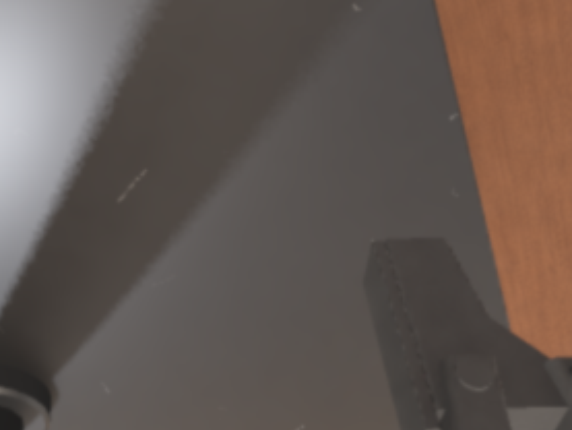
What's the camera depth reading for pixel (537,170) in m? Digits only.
1.811
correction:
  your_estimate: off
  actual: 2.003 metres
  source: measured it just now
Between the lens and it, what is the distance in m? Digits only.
2.003
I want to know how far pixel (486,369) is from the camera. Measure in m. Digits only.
0.116
